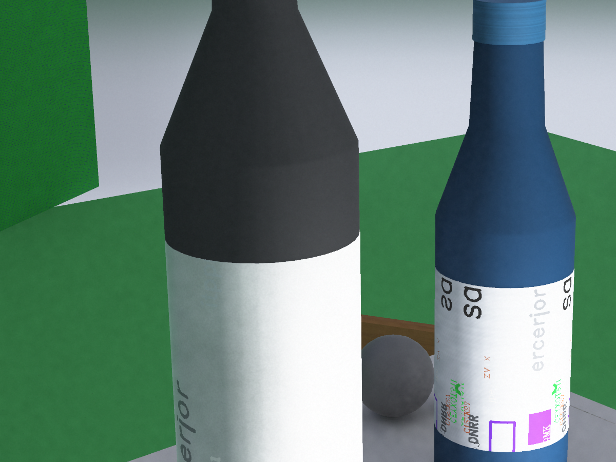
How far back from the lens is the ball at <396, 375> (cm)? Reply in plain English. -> It's 71.4 centimetres away.
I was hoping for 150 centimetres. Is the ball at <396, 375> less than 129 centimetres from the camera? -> Yes.
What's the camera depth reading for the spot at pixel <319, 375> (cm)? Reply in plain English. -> That's 53.3 centimetres.
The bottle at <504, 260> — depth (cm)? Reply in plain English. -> The bottle at <504, 260> sits about 58.1 centimetres away.
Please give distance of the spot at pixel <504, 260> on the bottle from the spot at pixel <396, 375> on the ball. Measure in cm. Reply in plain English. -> Around 15.1 centimetres.
